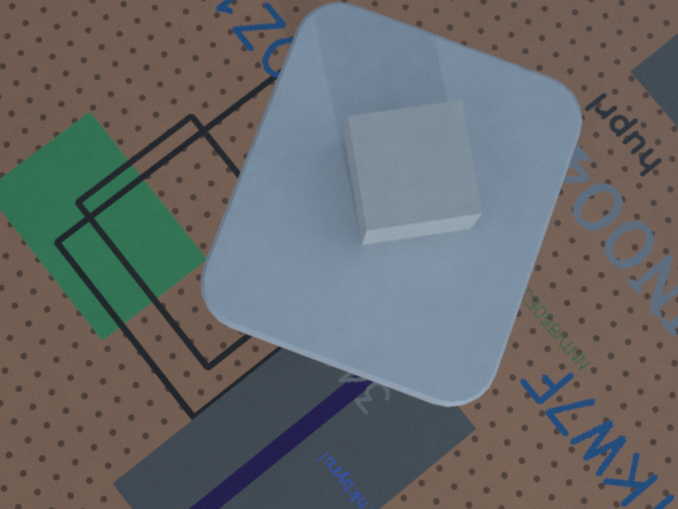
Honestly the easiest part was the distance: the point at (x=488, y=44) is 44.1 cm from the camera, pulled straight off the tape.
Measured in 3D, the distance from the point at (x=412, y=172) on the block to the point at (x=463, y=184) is 1.1 cm.
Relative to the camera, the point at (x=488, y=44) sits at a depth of 44.1 cm.
